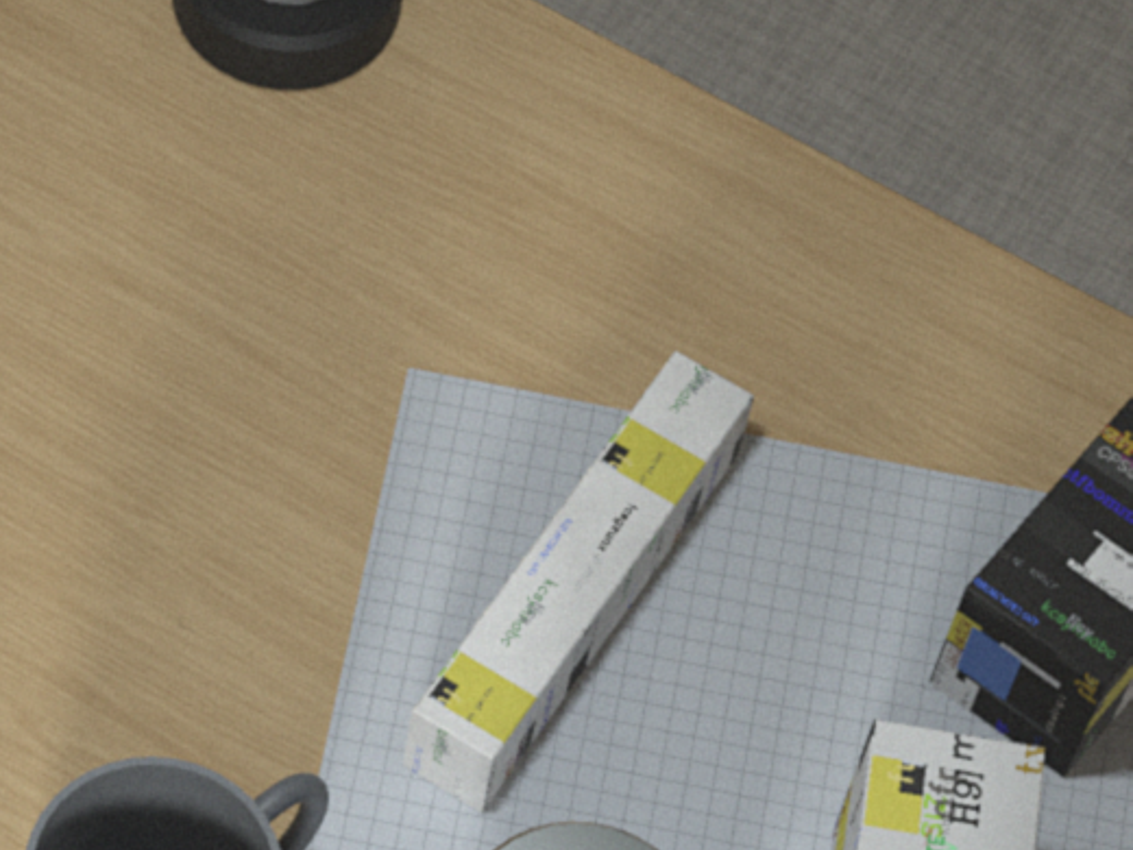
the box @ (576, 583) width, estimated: 0.04 m.
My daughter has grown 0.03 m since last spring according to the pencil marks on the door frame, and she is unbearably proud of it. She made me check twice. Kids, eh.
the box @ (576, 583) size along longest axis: 0.19 m.
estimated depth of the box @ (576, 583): 1.71 m.
